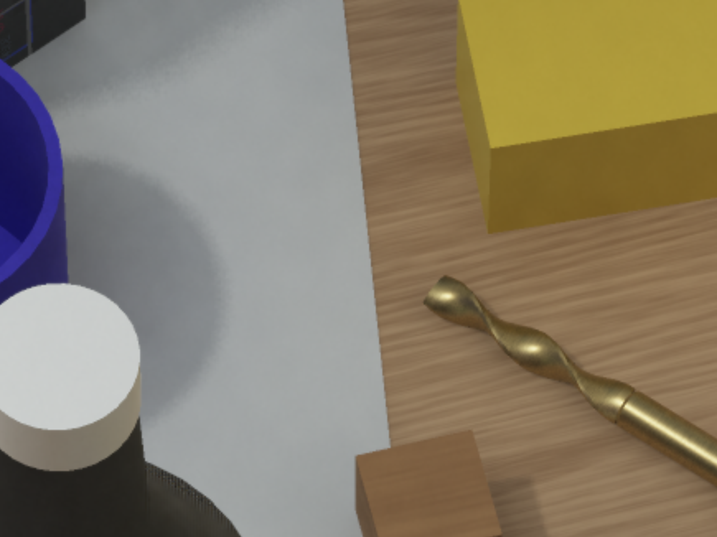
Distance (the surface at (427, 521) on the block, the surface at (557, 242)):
0.3 feet
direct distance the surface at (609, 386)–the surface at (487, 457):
0.1 feet
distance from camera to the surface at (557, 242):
7.3 feet
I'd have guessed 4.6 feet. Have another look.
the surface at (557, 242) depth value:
7.3 feet
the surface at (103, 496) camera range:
6.2 feet
